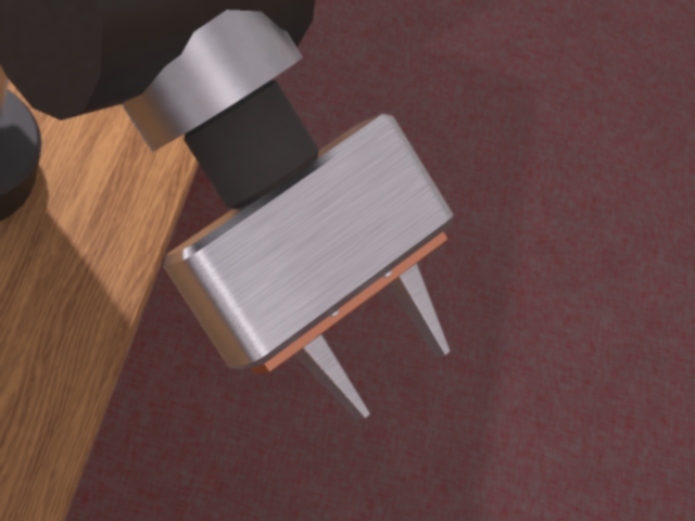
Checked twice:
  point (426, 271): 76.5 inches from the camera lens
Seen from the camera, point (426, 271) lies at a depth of 76.5 inches.
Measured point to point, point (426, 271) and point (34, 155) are 40 inches apart.
